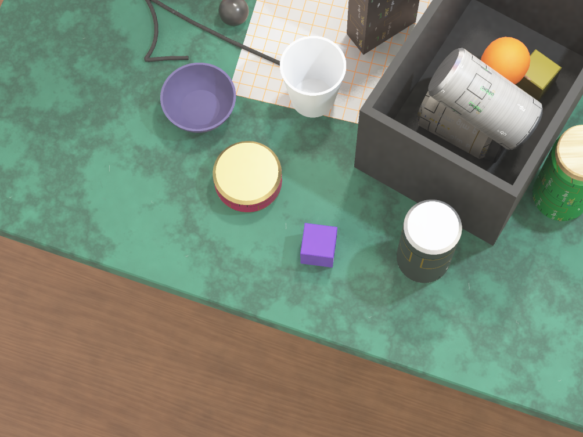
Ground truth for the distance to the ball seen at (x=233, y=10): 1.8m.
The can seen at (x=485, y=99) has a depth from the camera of 1.57m.
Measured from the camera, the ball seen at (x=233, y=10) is 1.8m away.
